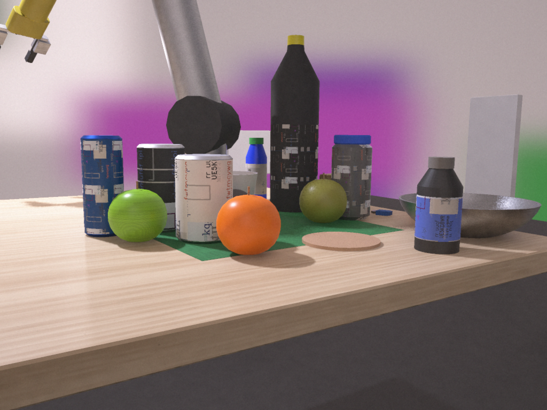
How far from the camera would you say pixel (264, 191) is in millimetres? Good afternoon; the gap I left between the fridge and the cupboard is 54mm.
Estimated at 1029mm.

